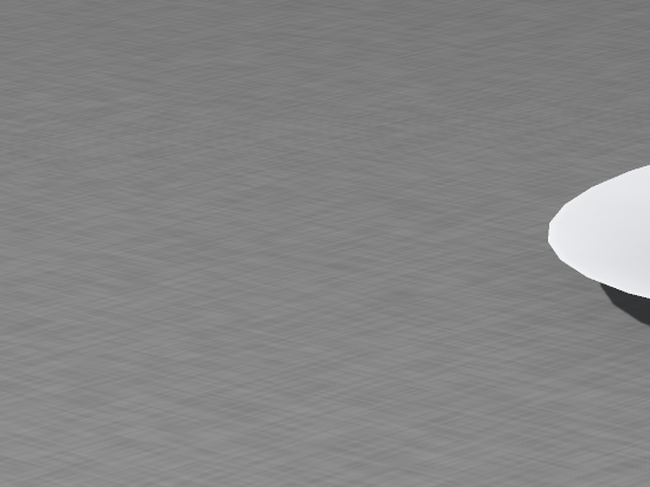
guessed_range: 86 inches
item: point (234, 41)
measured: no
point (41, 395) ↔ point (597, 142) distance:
12.6 inches
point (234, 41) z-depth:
64.4 inches
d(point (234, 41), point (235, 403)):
20.1 inches
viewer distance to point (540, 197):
53.2 inches
